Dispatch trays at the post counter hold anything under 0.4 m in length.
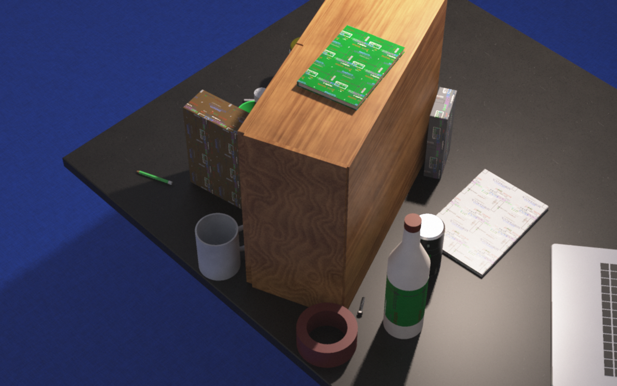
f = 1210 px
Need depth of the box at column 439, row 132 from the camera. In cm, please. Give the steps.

True span: about 19.6 cm
Opposite edges: (434, 177), (445, 88)
Apparent span = sqrt((445 - 434)^2 + (177 - 88)^2) = 90 px
Distance = focal length * true span / apparent span = 1210 * 19.6 / 90 = 263.5 cm
